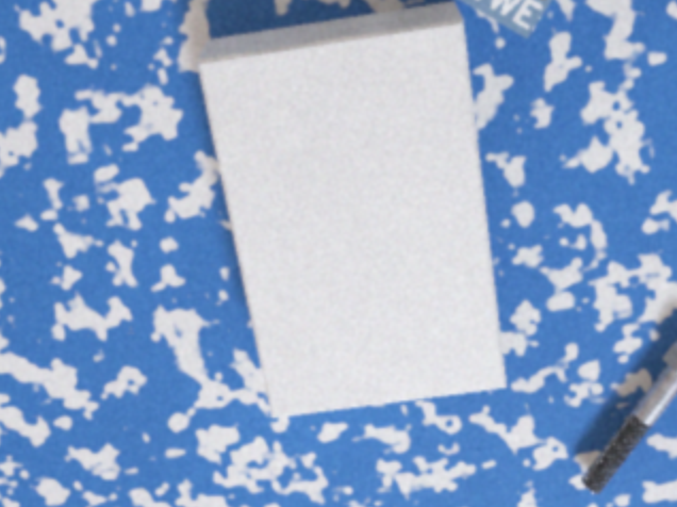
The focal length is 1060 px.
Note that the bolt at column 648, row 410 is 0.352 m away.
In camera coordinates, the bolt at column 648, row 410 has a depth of 0.352 m.
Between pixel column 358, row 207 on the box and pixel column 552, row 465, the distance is 0.13 m.
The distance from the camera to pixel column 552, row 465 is 0.373 m.
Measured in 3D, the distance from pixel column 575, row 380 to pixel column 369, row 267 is 0.093 m.
